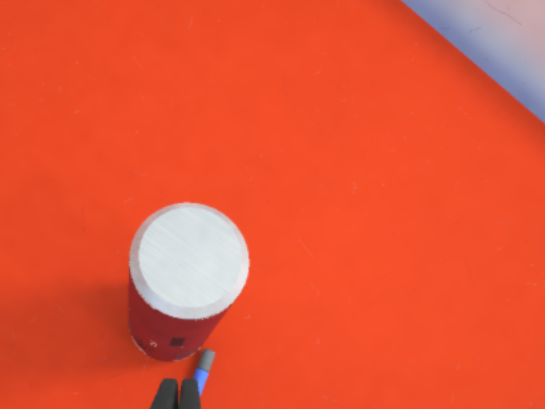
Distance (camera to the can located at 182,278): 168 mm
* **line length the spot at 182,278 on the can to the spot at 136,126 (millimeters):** 149
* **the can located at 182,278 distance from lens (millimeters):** 168
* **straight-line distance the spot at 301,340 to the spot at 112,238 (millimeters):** 104
